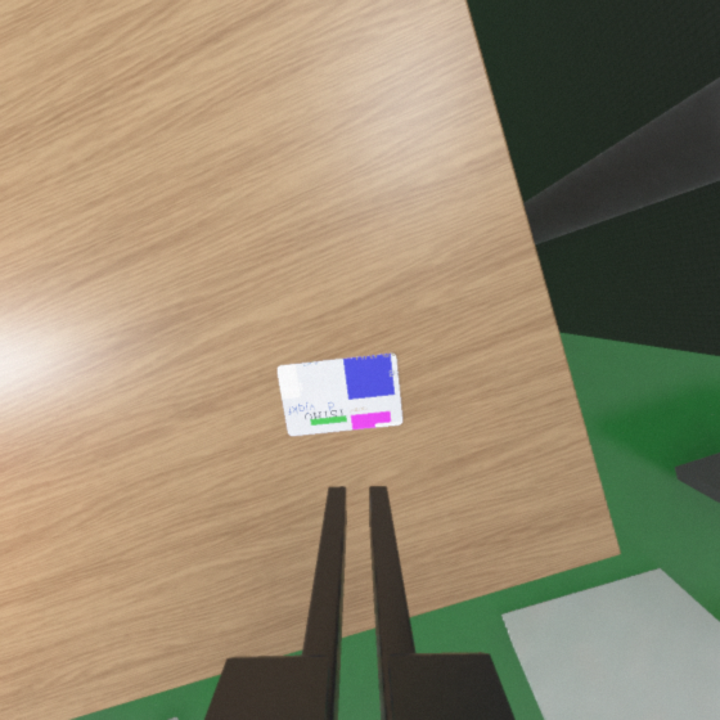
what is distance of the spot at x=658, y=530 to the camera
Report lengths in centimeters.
approximately 121.4 centimetres

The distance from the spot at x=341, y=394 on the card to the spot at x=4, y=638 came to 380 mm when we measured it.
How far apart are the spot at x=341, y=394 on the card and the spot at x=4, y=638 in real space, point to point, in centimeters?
38 centimetres

